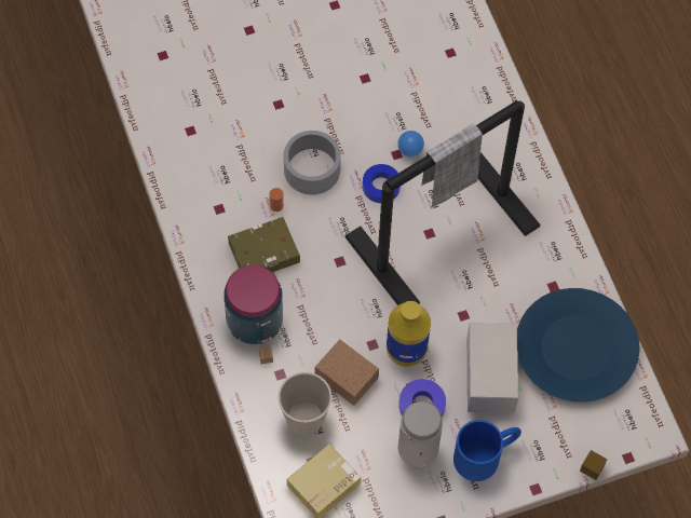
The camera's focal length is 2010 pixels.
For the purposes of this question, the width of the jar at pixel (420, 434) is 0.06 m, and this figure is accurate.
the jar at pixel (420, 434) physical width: 0.06 m
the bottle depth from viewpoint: 3.02 m
